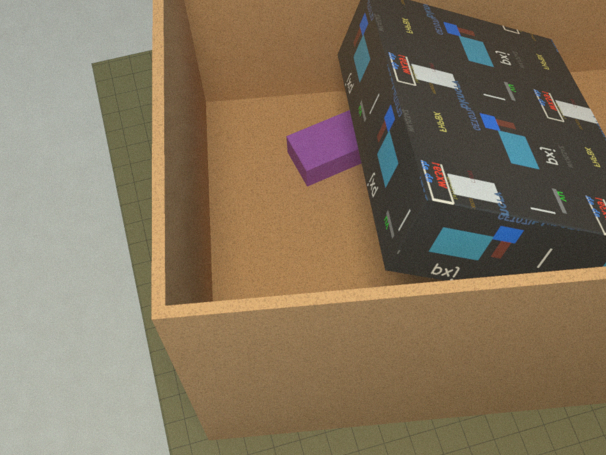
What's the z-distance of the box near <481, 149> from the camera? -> 518 millimeters
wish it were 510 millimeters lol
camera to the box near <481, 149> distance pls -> 518 millimeters
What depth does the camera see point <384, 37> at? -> 581 millimeters
